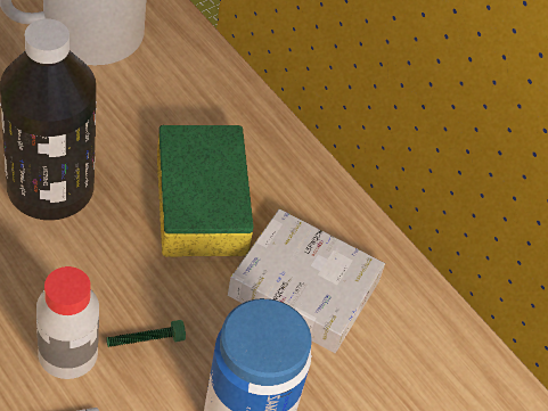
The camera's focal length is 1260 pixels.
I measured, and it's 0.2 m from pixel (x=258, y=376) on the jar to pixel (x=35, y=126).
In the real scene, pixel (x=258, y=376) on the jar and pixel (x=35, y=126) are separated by 0.2 m, point to point.
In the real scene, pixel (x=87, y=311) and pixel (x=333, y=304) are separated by 0.153 m, point to point.
